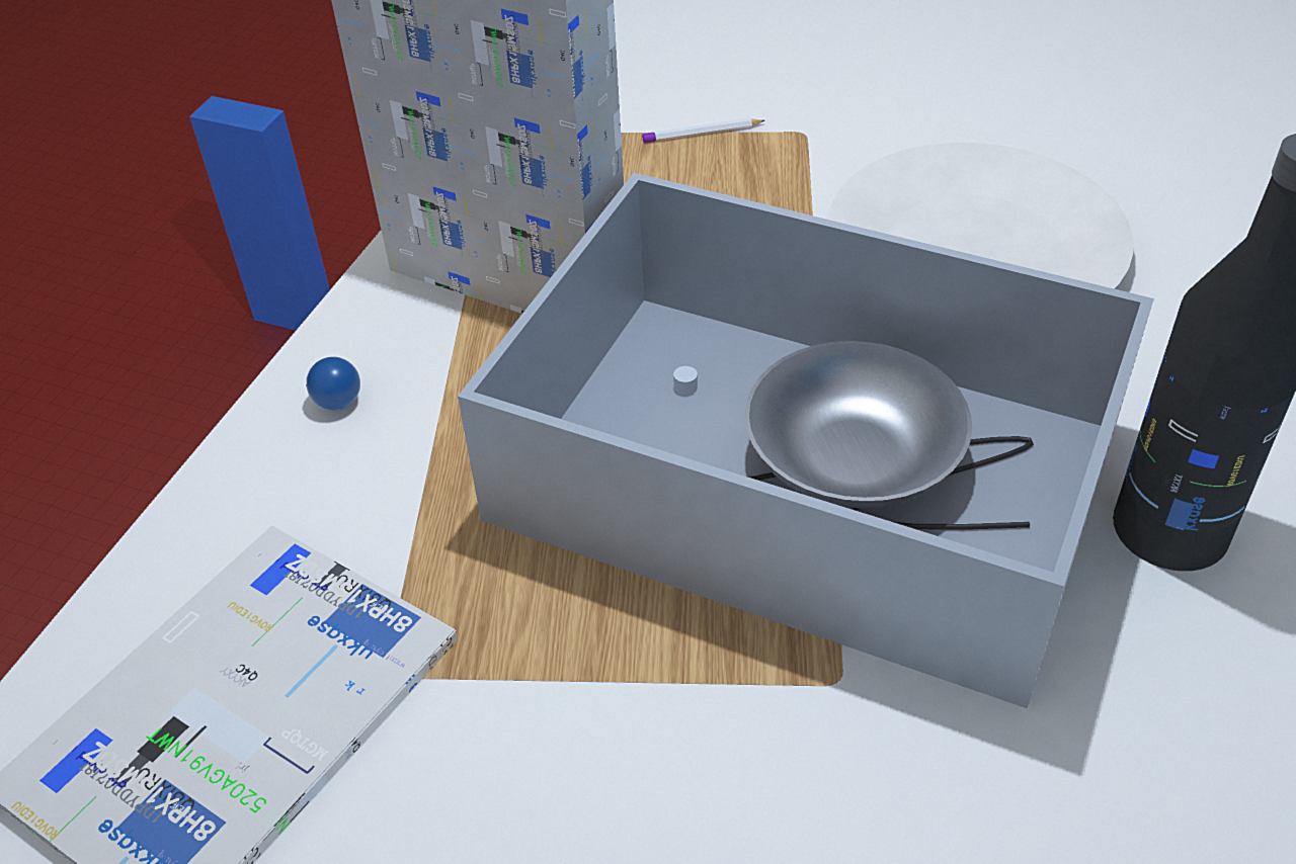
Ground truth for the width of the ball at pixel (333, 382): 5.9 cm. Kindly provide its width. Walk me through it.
True size = 5.9 cm (your figure)
So the width is 5.9 cm.
